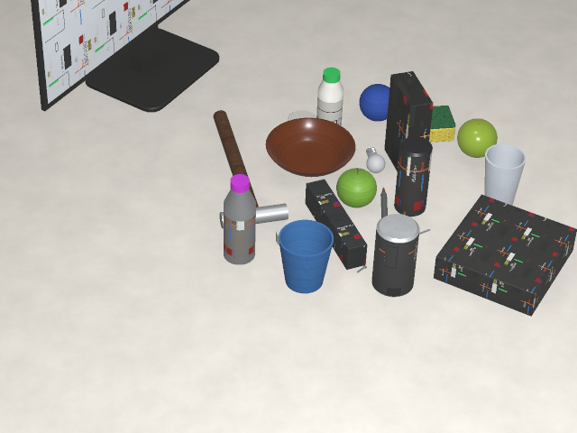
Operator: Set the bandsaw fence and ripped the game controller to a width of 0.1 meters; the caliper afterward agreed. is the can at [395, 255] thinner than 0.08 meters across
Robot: yes
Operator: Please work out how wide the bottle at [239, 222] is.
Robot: 0.05 meters
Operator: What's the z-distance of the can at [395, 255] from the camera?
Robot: 2.34 meters
